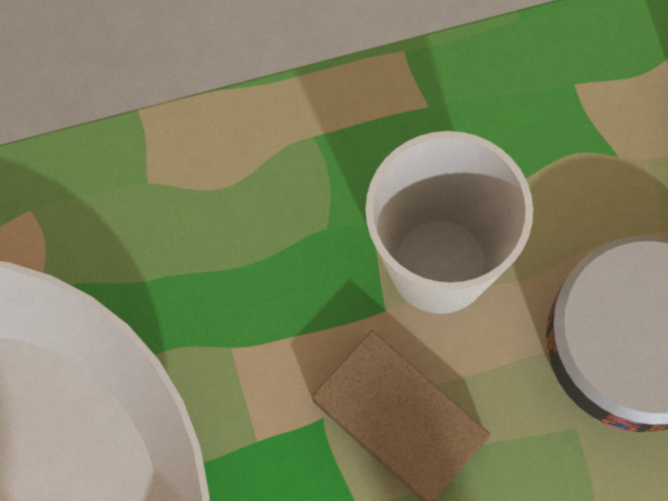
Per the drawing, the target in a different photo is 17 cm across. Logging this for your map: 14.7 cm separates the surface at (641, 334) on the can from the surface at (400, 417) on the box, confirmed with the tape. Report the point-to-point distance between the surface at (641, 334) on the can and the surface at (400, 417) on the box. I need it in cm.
14.7
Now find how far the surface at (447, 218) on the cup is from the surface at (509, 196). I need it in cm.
8.7
